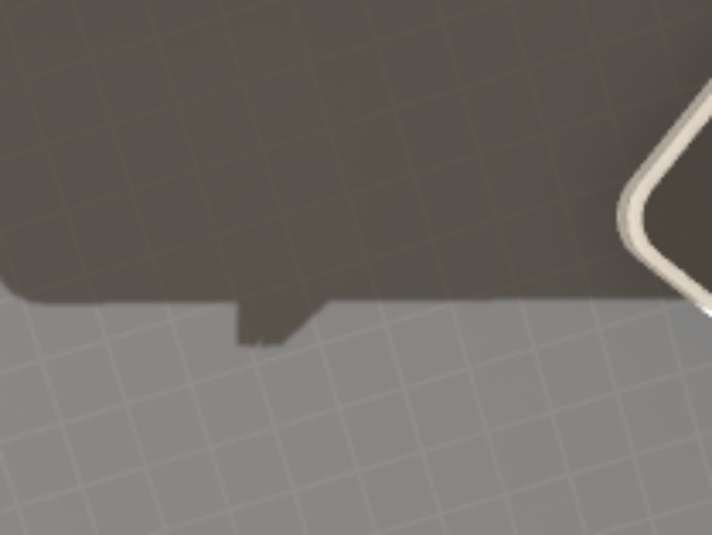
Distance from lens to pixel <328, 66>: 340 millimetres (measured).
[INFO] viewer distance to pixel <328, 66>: 340 millimetres
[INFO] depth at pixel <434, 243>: 349 millimetres
